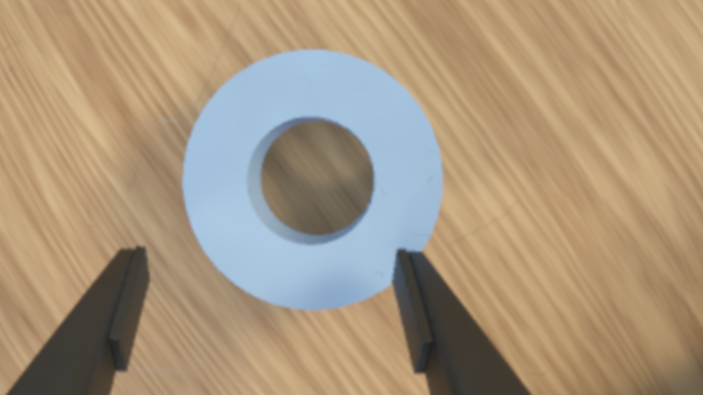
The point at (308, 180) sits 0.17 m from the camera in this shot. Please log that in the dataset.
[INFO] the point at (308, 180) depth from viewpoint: 0.17 m
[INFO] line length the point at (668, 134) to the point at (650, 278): 0.043 m
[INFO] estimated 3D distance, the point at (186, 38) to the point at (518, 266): 0.116 m
